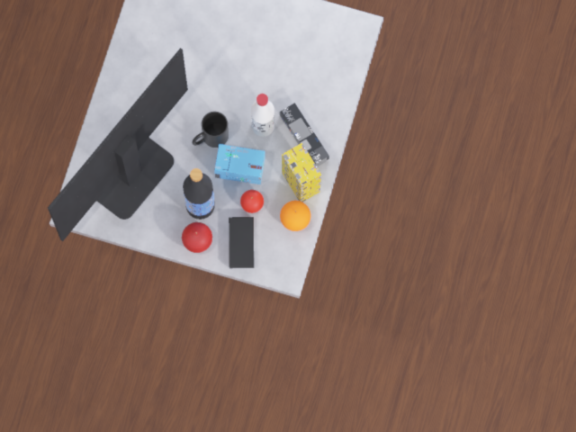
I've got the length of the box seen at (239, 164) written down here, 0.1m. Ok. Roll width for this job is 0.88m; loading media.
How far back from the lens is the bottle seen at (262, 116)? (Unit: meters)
That's 4.33m.
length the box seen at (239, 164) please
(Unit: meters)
Using the given value, 0.1m.
